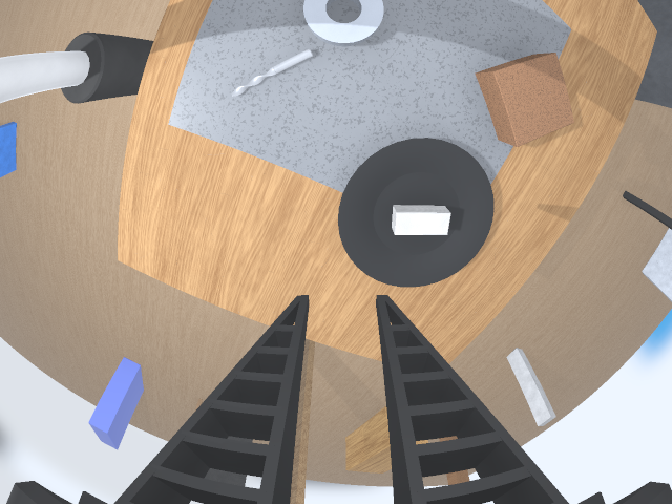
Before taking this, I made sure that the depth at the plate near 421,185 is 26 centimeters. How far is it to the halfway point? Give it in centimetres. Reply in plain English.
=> Going by the figure you gave, it's 13 centimeters.
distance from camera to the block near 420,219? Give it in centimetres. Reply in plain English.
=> That's 26 centimeters.
